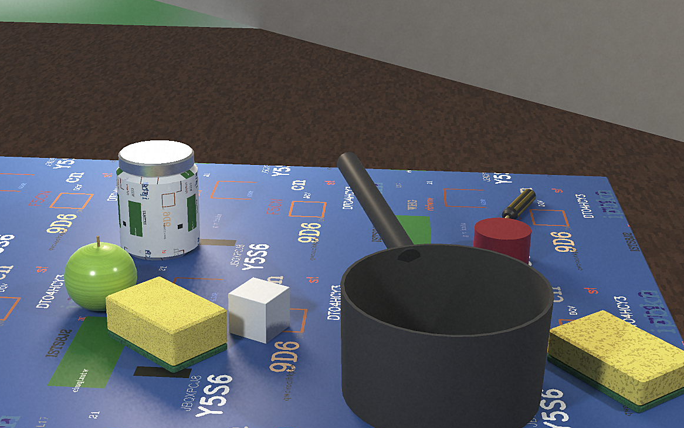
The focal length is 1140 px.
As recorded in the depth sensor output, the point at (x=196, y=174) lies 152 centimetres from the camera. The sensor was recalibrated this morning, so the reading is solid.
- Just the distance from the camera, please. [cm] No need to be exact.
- 152 centimetres.
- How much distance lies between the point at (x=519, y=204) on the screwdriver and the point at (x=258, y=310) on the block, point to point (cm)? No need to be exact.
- 53 centimetres.
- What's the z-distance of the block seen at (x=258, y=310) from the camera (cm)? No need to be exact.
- 130 centimetres.
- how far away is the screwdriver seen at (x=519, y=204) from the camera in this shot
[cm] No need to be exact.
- 168 centimetres.
